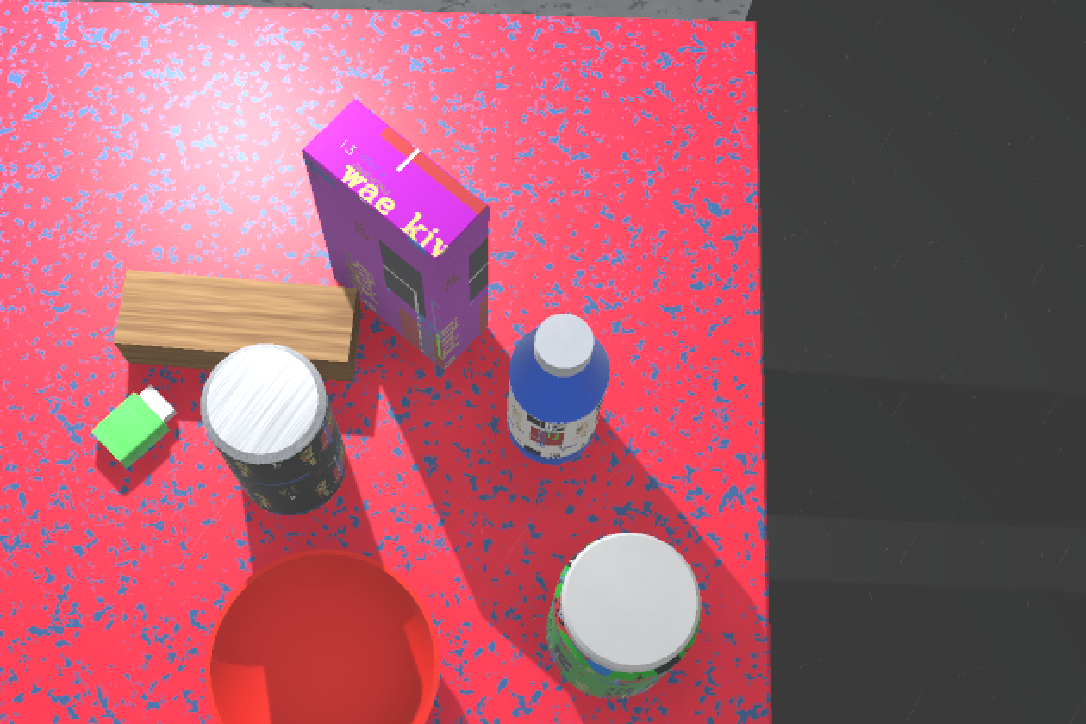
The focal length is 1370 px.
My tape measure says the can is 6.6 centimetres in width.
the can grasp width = 6.6 centimetres
